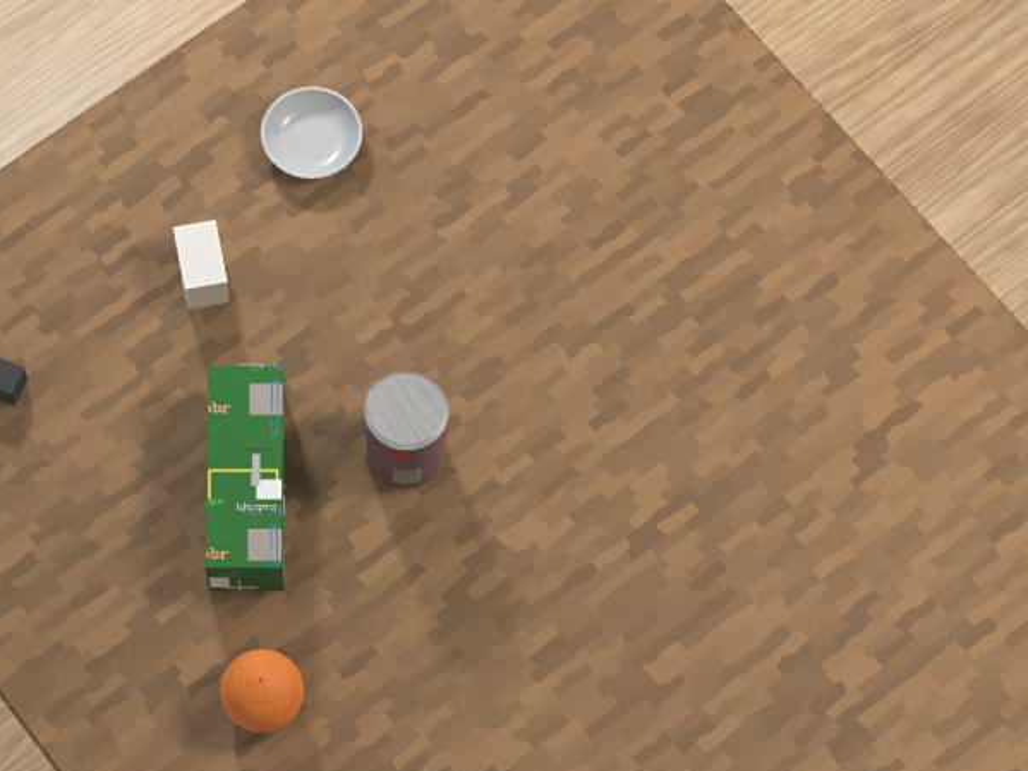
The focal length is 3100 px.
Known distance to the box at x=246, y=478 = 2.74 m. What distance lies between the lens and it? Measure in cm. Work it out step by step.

Distance from the camera = 274.0 cm (as stated)
There's nothing to calculate: the depth is 274.0 cm.
